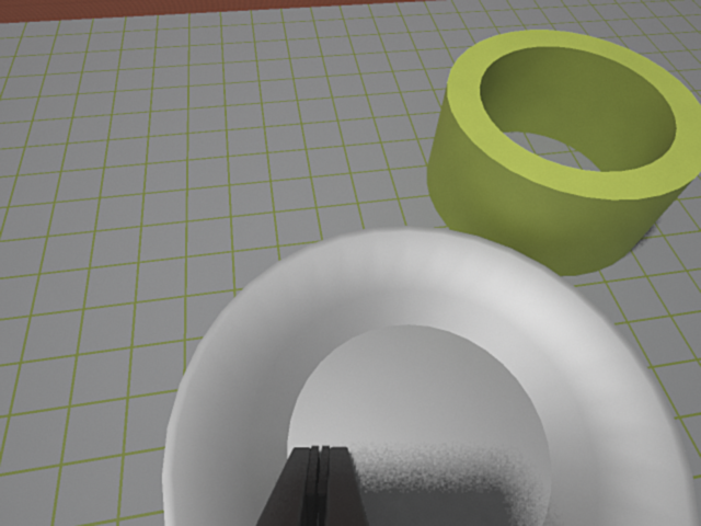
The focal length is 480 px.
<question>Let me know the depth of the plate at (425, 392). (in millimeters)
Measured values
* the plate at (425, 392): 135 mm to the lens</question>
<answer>135</answer>
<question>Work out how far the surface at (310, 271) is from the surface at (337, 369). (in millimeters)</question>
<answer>29</answer>
